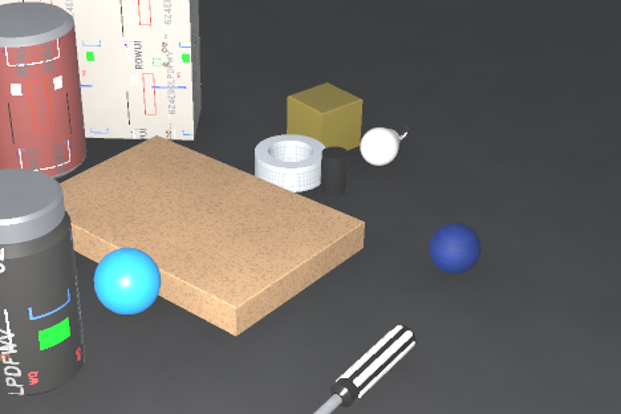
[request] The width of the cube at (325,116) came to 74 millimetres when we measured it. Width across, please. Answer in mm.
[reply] 74 millimetres wide.
